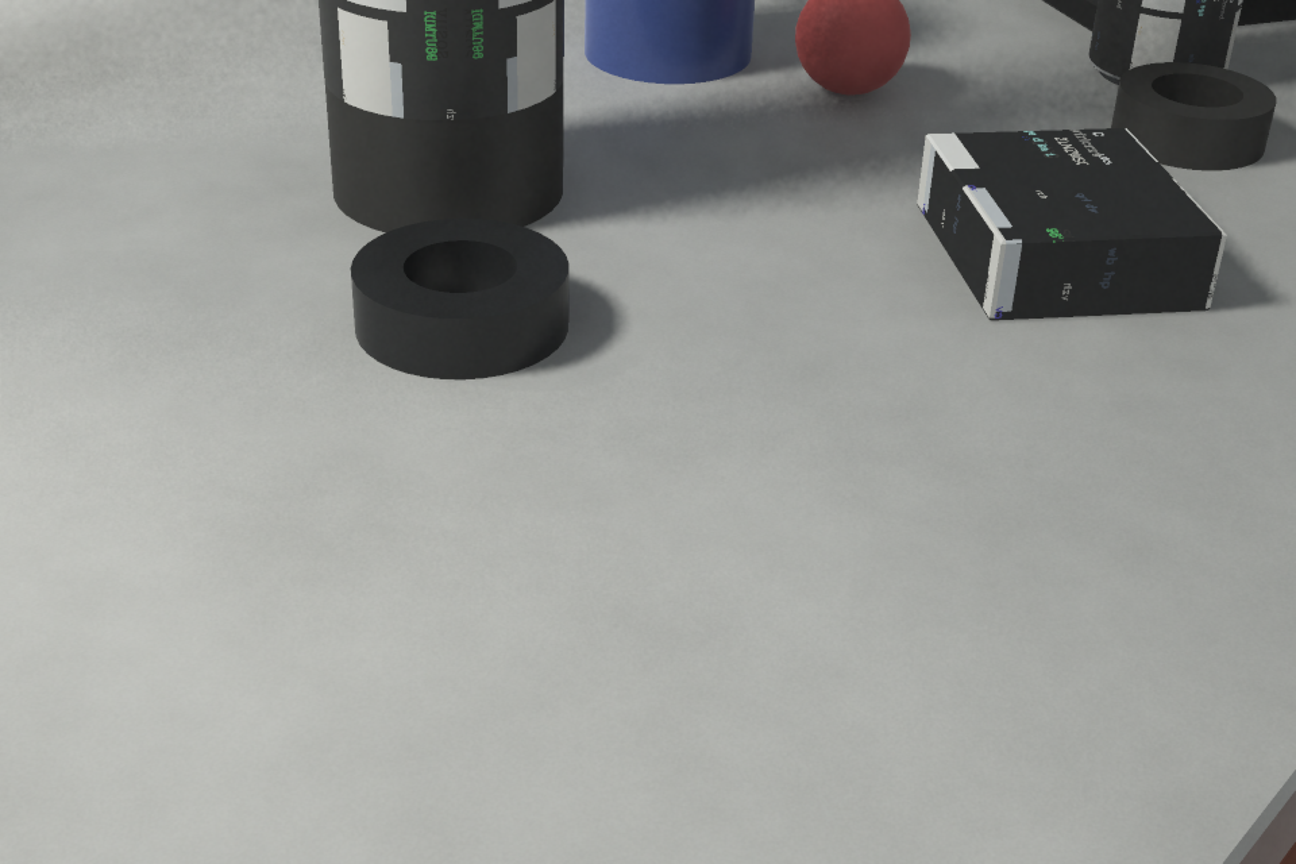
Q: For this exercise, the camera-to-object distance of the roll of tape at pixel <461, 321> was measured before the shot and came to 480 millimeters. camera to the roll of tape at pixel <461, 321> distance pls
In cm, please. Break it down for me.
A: Depth ≈ 48.0 cm (given)
Answer: 48.0 cm
